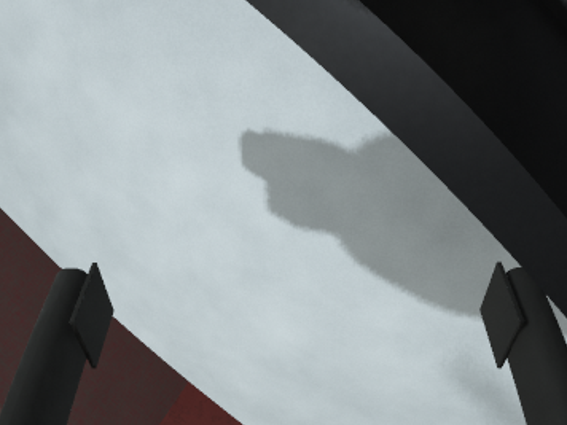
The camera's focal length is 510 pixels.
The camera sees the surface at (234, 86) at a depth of 6 inches.
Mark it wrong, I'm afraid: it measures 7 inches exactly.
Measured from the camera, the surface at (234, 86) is 7 inches away.
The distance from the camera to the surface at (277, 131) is 7 inches.
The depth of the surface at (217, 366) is 12 inches.
